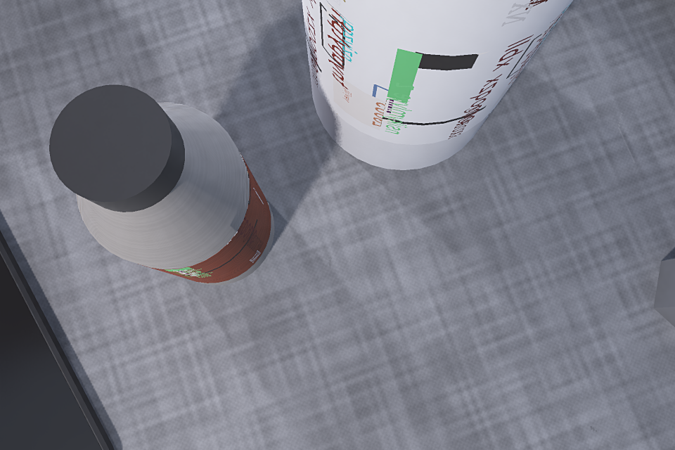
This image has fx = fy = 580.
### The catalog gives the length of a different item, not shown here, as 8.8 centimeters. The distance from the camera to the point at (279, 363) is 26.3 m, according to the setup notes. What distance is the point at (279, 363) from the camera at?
26.3 m can't be right. It looks like about 26.3 centimeters.

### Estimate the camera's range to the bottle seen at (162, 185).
14.6 centimeters

